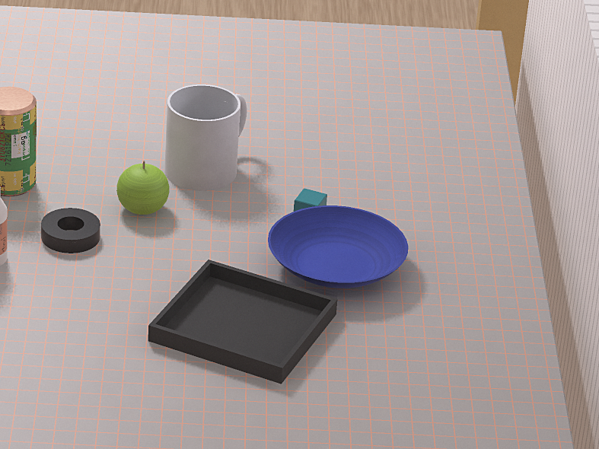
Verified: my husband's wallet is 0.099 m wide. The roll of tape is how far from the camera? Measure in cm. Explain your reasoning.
True size: about 6.9 cm
Edge pixels: (41, 230), (100, 230)
Size in the image = 100 - 41 = 59 px
Focal length: about 2360 px
Depth = focal length * true size / size in the image = 2360 * 6.9 / 59 = 276.0 cm
